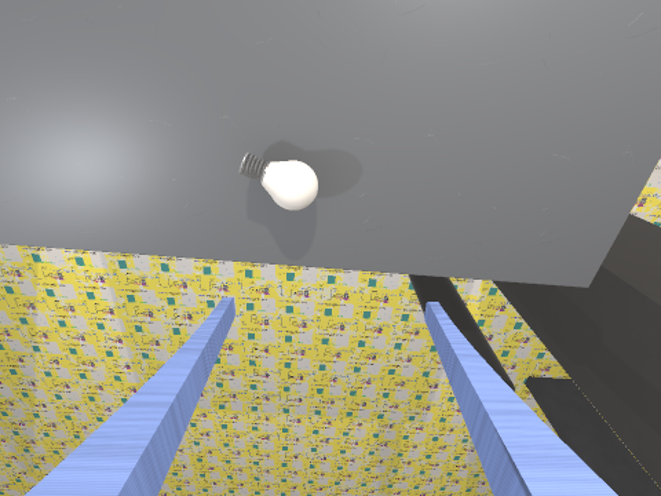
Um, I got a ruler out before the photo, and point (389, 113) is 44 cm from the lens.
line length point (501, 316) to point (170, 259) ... 169 cm
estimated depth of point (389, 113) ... 44 cm
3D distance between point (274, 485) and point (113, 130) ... 280.2 cm
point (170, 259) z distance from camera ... 151.2 cm
